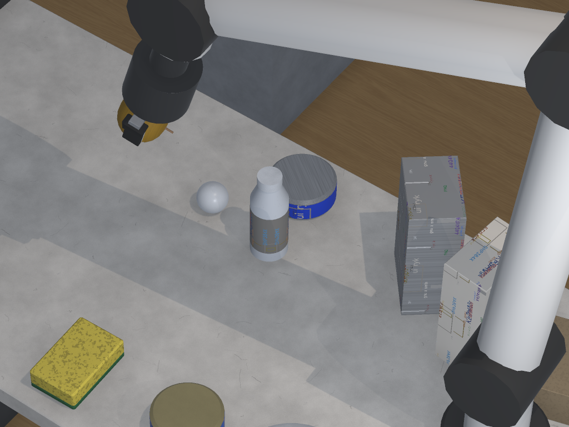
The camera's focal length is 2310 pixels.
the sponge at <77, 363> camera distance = 2.65 meters
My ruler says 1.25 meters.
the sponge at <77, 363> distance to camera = 1.25 meters
